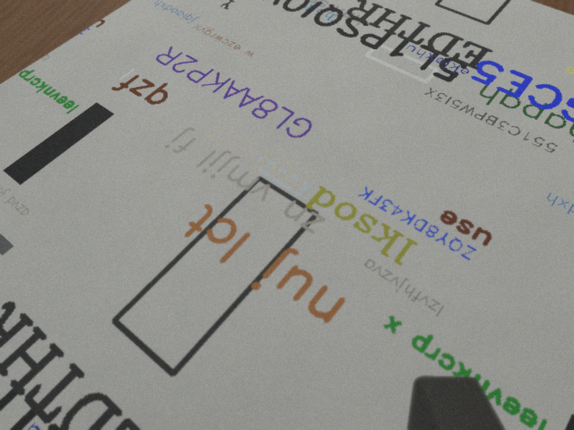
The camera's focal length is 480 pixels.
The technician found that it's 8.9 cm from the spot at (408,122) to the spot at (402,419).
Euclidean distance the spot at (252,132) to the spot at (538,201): 8.6 cm.
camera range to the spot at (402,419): 10.4 cm.
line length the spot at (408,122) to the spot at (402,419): 8.9 cm.
